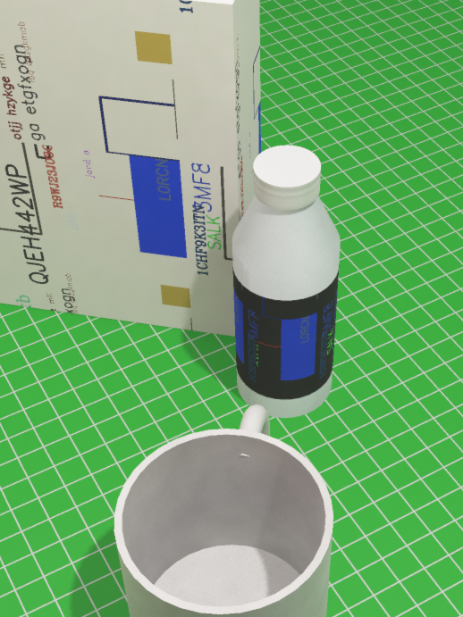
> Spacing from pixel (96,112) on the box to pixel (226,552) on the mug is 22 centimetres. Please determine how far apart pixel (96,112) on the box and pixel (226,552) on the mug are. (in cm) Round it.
22 centimetres
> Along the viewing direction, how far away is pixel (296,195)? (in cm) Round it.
49 centimetres
